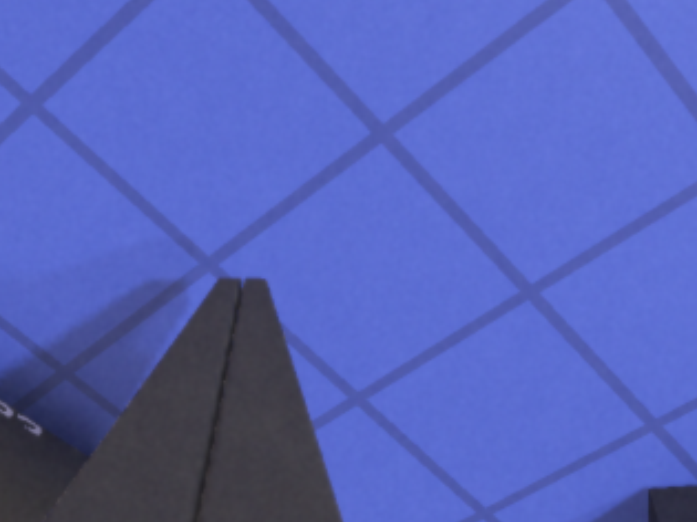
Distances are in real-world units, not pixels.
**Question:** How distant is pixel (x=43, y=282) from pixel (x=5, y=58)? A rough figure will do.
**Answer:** 5 cm

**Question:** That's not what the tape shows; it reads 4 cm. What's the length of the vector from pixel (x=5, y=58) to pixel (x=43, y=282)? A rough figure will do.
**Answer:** 4 cm

